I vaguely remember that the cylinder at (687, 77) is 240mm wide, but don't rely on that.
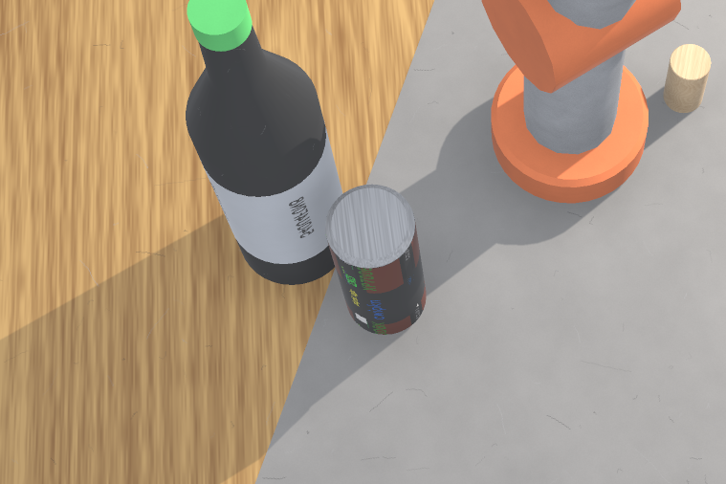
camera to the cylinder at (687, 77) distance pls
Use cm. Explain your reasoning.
Actual span ≈ 2.7 cm
Edge pixels: (666, 74), (706, 82)
Span in the image = √((706 − 666)² + (82 − 74)²) = 41 px
Focal length ≈ 1560 px
Distance = focal length × actual span / span in the image = 1560 × 2.7 / 41 = 102.7 cm
